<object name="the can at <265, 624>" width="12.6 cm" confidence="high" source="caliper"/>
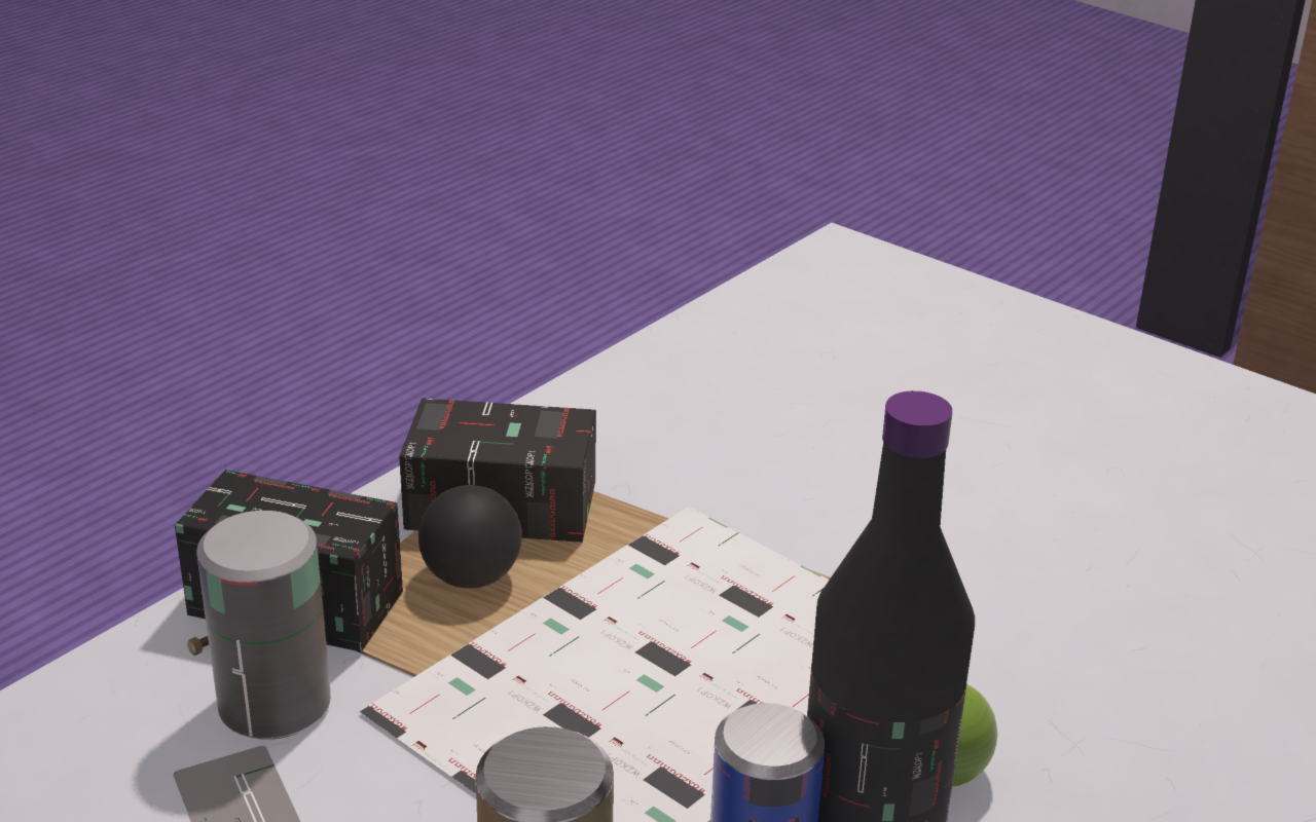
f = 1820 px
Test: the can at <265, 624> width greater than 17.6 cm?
No
